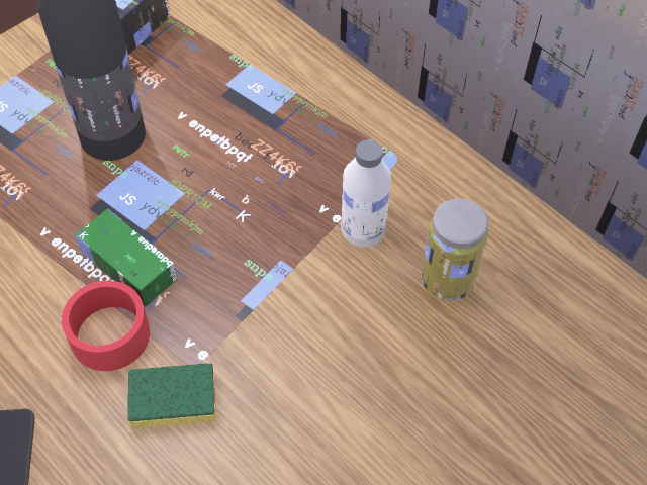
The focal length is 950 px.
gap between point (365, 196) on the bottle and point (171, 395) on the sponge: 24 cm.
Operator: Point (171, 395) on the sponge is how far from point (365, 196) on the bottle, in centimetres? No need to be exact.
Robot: 24
